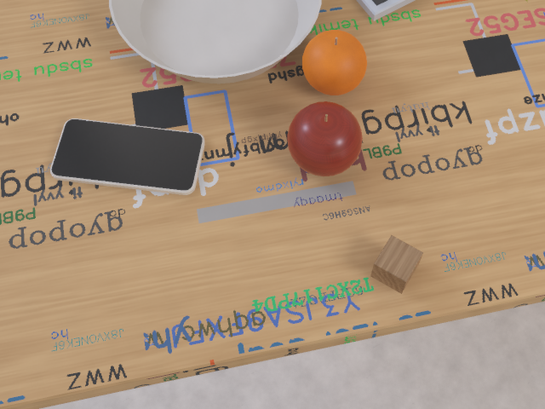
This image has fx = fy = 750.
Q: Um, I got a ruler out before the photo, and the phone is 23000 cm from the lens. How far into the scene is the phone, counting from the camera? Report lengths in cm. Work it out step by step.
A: 23000 cm can't be right, so I'll go by the picture.
Real size ~ 15.1 cm
Edge pixels: (57, 148), (199, 164)
Apparent size = sqrt((199 - 57)**2 + (164 - 148)**2) = 143 px
Distance = focal length * real size / apparent size = 750 * 15.1 / 143 = 79.2 cm
